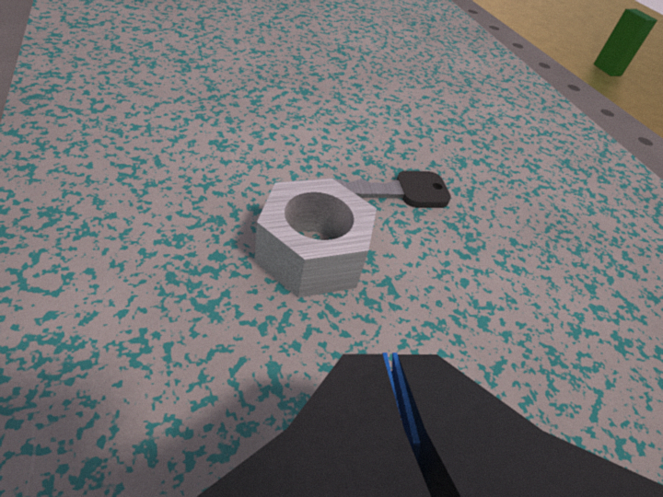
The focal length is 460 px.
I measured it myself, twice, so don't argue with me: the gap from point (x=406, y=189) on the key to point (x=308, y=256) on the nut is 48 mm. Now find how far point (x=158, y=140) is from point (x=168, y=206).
27 mm
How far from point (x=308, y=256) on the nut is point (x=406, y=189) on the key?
48 mm
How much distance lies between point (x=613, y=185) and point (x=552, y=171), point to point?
20 mm
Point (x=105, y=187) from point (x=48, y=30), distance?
88 mm
